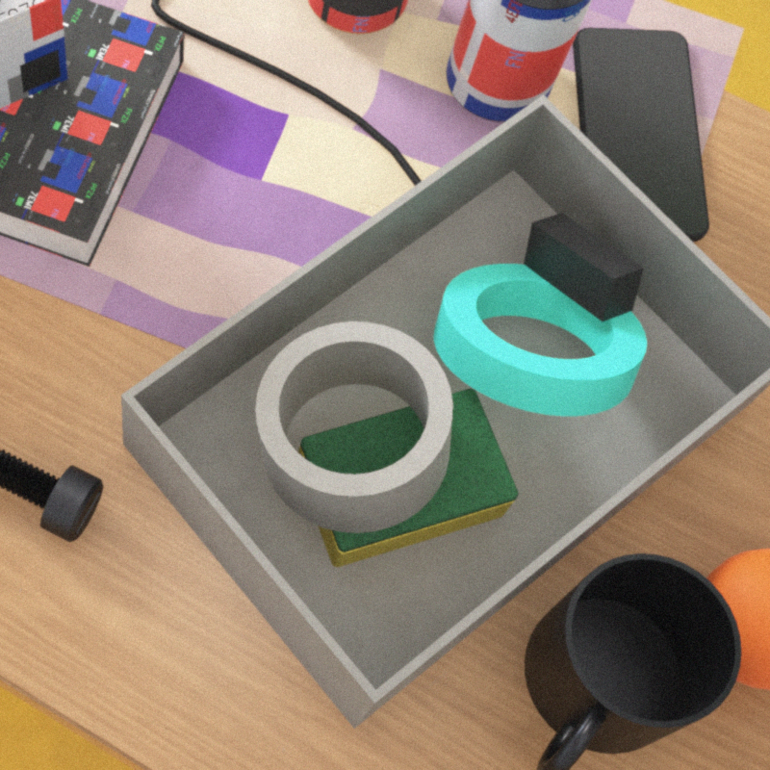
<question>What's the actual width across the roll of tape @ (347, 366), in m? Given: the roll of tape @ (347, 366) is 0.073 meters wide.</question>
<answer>0.073</answer>
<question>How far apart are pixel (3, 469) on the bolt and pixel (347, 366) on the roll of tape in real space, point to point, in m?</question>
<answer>0.147</answer>
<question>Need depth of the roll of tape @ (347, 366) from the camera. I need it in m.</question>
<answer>0.601</answer>
